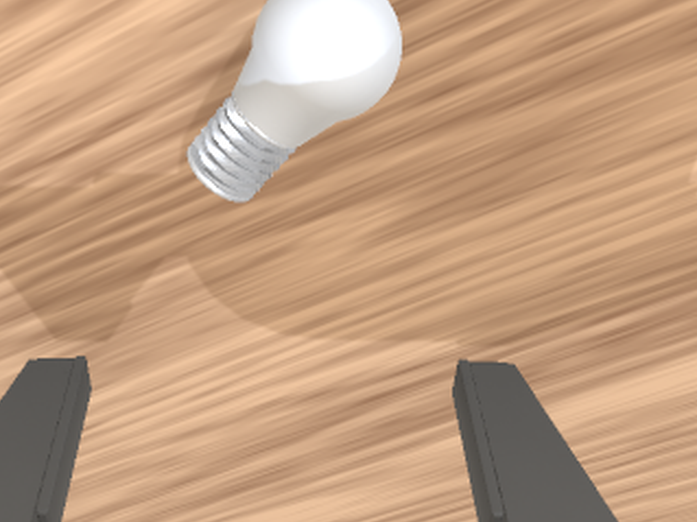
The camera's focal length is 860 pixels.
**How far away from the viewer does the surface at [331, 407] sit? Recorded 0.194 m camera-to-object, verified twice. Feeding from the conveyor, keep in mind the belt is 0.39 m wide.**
0.194 m

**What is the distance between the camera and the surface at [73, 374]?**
approximately 0.161 m

